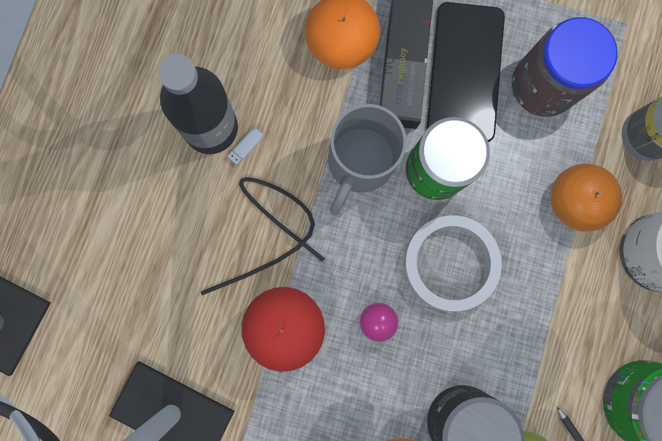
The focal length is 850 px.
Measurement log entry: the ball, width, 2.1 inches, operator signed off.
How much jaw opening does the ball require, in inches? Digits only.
2.1
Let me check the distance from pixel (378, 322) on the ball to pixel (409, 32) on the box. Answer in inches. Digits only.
16.3
